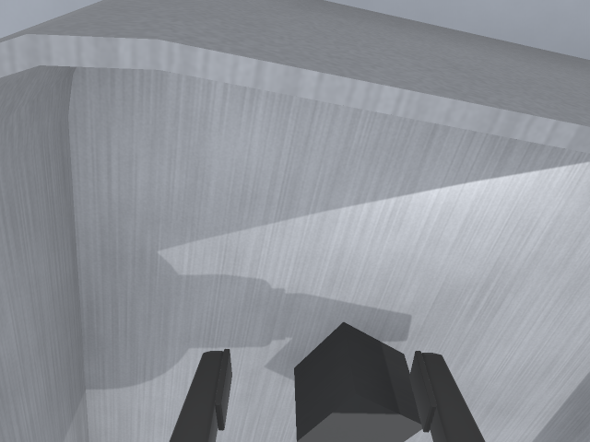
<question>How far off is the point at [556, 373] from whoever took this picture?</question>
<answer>Looks like 18.1 centimetres.</answer>
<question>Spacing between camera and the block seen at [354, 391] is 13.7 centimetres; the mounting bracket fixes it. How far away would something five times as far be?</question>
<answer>It works out to 68.5 centimetres.</answer>
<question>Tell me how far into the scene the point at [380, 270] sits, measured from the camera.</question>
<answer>That's 14.9 centimetres.</answer>
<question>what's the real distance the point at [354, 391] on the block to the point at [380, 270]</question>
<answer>I get 3.9 centimetres.</answer>
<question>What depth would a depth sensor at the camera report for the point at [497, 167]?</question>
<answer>It's 13 centimetres away.</answer>
